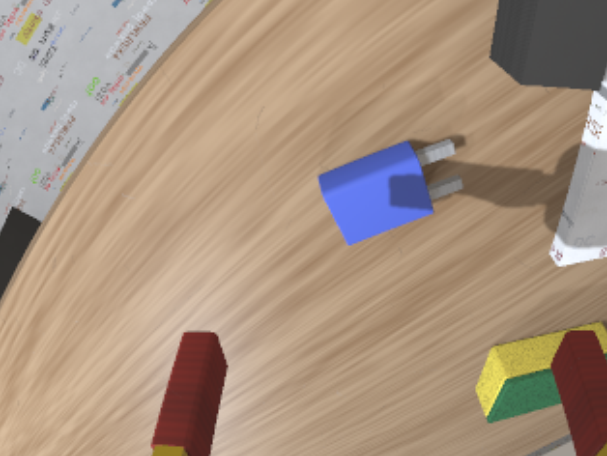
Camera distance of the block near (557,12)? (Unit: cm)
14.1 centimeters
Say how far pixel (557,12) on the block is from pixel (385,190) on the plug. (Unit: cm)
10.6 centimeters
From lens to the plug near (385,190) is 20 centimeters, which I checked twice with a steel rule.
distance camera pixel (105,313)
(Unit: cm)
25.1 centimeters
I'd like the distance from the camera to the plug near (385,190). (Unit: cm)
20 centimeters
